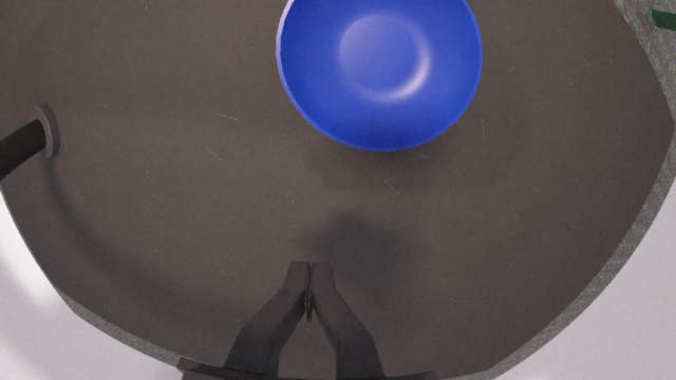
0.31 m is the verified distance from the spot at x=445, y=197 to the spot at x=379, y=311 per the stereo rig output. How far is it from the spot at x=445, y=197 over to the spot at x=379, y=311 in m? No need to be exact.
0.31 m
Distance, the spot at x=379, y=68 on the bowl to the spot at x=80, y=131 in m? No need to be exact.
I get 0.52 m.
